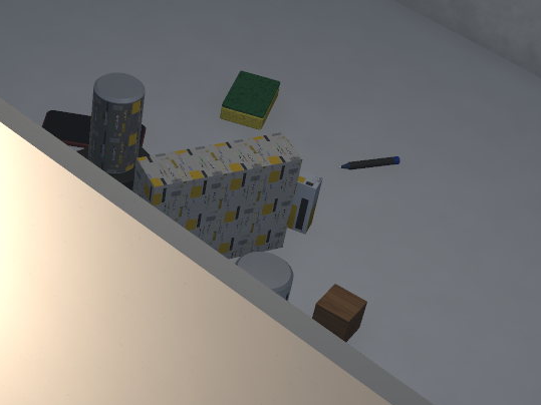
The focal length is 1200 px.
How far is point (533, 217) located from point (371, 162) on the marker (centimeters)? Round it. 25 centimetres.
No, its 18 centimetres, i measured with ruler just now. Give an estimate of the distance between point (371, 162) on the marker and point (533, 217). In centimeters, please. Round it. 18 centimetres.
